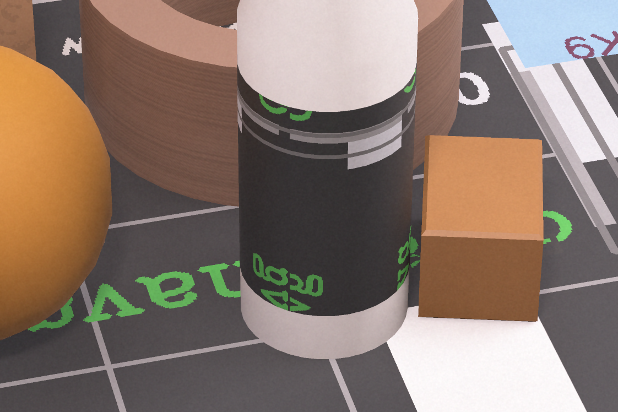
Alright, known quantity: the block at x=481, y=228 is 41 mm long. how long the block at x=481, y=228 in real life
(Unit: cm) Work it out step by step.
Actual size = 4.1 cm (as stated)
No estimate is needed, so the answer is 4.1 cm.
